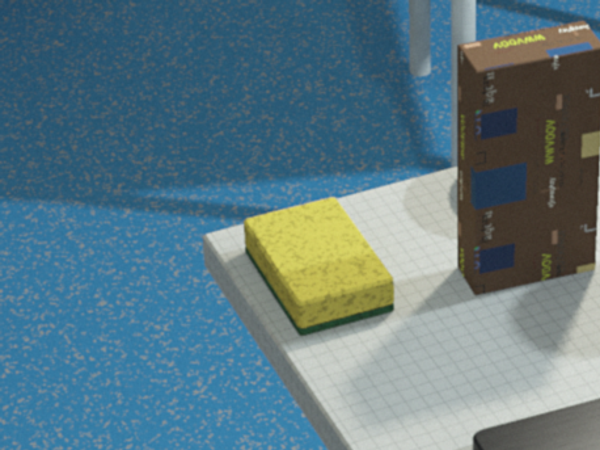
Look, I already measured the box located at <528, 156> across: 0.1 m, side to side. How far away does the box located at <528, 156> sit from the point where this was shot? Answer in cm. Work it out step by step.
Physical size ≈ 10.0 cm (as stated)
Endpoints: (457, 158), (599, 158)
Size in the image = 599 − 457 = 142 px
Focal length ≈ 2500 px
Depth = focal length × physical size ÷ size in the image = 2500 × 10.0 ÷ 142 = 176.1 cm
